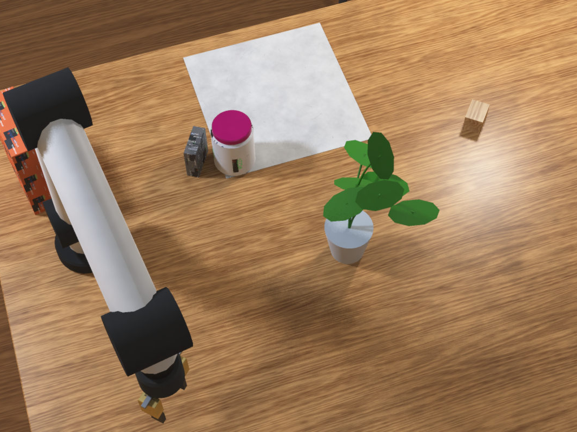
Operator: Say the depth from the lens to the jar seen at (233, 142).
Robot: Around 2.08 m.
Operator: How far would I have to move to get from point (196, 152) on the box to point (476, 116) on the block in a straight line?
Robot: The distance is about 0.6 m.
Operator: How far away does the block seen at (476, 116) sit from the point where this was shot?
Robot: It's roughly 2.21 m from the lens.
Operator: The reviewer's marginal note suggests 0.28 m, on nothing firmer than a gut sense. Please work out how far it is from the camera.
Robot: The depth is 2.21 m.
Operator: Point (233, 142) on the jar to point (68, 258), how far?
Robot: Roughly 0.4 m.
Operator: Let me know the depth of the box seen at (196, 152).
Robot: About 2.12 m from the camera.
